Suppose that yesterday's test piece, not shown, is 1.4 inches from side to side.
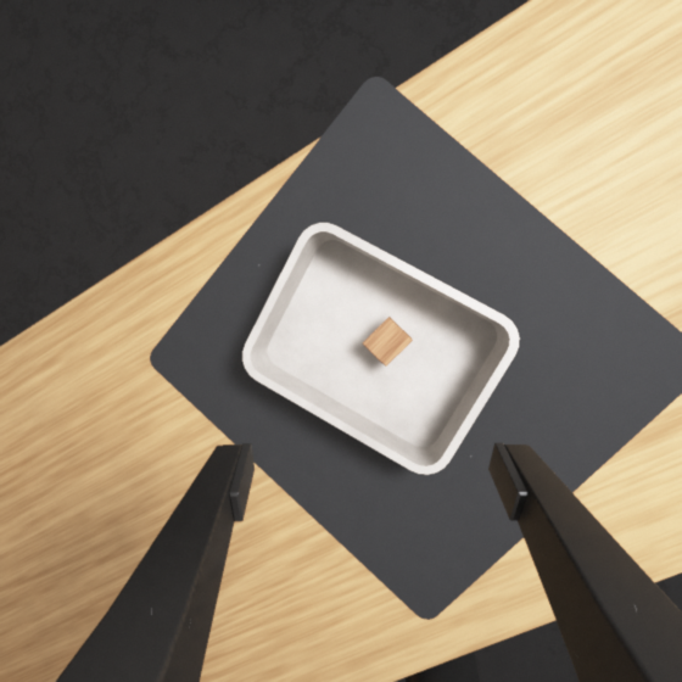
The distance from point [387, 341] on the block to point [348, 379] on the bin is 3 inches.
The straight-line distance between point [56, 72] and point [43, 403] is 54 inches.
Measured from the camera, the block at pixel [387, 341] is 16 inches away.
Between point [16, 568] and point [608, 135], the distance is 33 inches.
